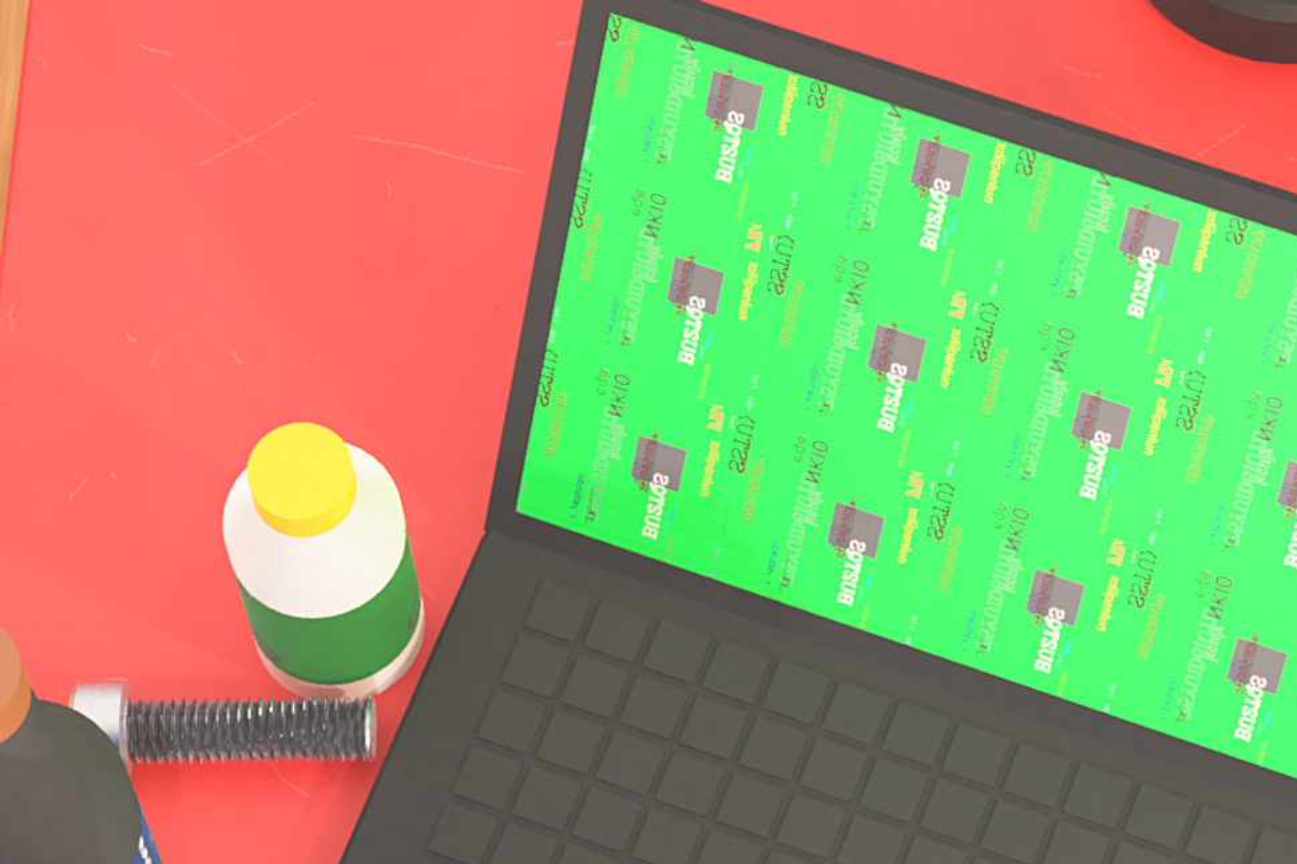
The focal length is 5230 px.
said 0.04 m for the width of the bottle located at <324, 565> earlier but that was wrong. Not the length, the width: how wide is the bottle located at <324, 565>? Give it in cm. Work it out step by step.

Distance ≈ 150.6 cm
Opposite edges: (237, 584), (408, 541)
Span in the image = √((408 − 237)² + (584 − 541)²) = 176 px
Physical span = distance × span in the image / focal length = 150.6 × 176 / 5230 = 5.1 cm
